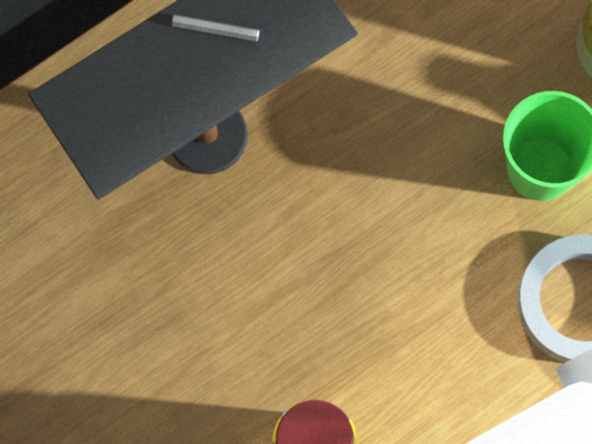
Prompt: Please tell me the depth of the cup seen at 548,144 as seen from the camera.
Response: 170cm

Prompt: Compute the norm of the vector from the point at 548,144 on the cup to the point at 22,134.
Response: 46cm

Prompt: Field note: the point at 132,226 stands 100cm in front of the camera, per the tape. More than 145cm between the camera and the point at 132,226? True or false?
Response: False

